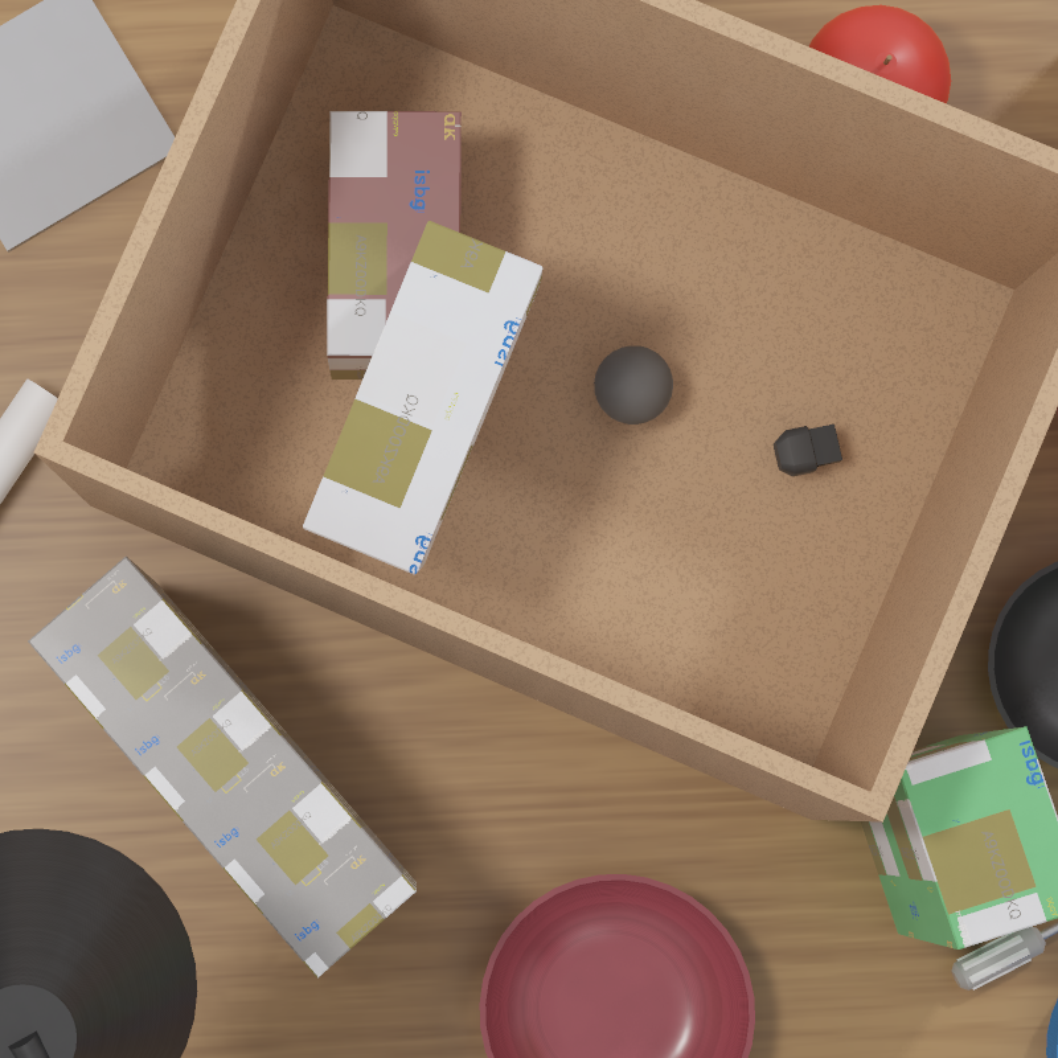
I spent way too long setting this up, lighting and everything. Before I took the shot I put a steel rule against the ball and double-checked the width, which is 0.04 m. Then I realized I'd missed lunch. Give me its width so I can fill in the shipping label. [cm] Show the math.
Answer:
Real size ≈ 4.0 cm (as stated)
Answer: 4.0 cm
